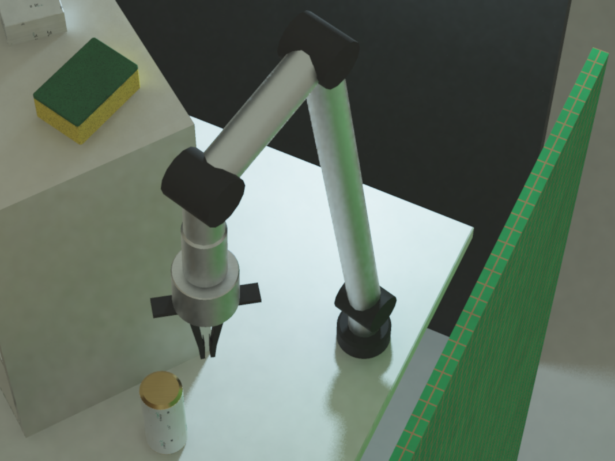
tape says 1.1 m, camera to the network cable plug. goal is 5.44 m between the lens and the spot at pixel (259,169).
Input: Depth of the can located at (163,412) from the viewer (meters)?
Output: The depth is 2.31 m.
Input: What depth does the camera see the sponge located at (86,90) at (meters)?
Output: It's roughly 2.04 m from the lens.
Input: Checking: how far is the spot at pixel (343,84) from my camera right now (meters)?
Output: 1.9 m.
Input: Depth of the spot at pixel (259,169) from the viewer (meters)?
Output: Looks like 2.65 m.
